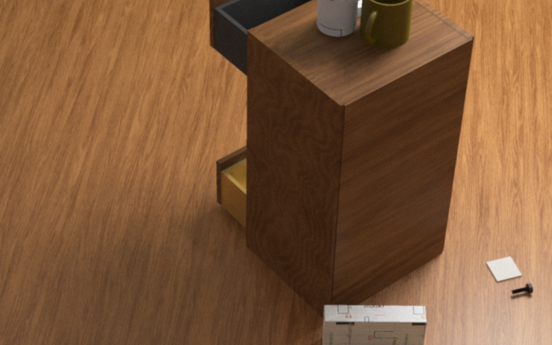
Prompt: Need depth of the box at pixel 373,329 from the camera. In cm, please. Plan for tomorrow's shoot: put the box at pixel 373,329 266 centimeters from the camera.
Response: Around 252 centimeters.

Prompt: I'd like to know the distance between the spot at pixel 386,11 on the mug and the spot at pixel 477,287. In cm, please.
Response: I'd say 63 centimeters.

